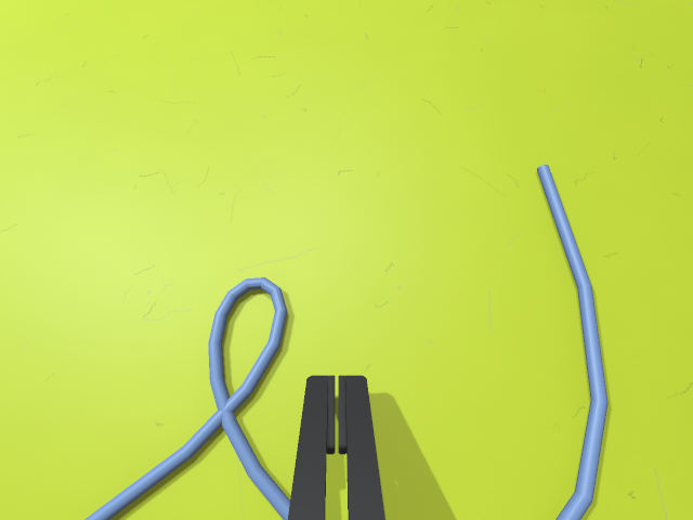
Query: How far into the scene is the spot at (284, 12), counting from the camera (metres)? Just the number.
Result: 0.21
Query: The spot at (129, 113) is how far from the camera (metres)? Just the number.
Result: 0.182
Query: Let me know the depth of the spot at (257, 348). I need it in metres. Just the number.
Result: 0.135
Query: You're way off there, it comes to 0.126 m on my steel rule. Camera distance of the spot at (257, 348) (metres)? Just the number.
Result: 0.126
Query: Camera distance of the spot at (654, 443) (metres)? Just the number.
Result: 0.112
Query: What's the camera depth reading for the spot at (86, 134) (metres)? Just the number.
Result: 0.165
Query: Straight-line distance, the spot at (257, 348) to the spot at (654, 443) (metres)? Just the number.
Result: 0.132
